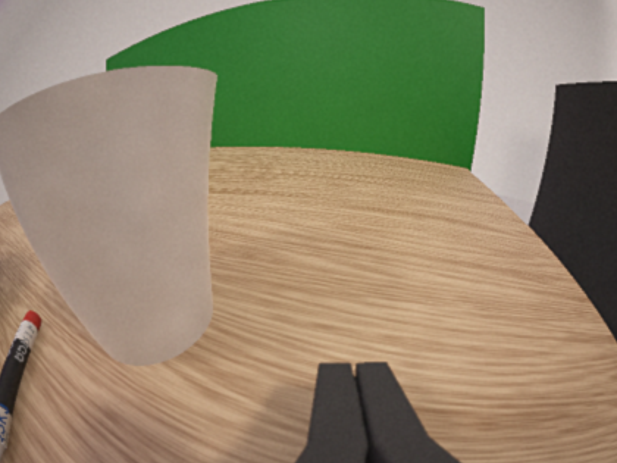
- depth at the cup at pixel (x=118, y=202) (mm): 58
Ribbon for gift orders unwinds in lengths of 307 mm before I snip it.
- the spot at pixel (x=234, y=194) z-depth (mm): 284
